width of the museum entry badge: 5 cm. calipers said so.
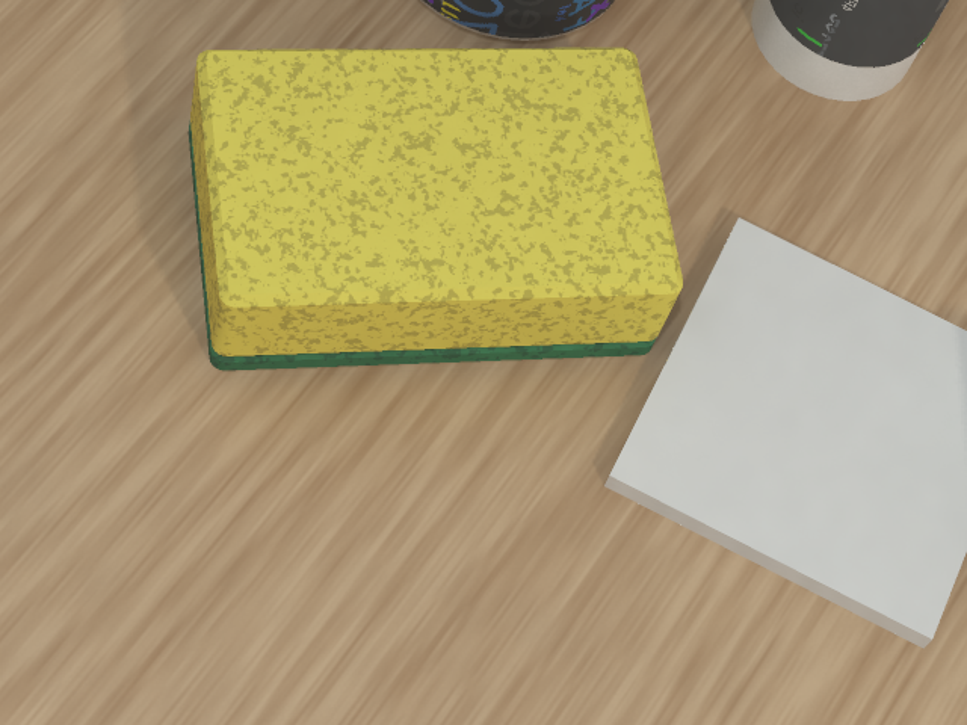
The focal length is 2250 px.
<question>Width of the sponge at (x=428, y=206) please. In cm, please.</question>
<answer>7.5 cm</answer>
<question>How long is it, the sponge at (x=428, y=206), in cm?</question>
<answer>11 cm</answer>
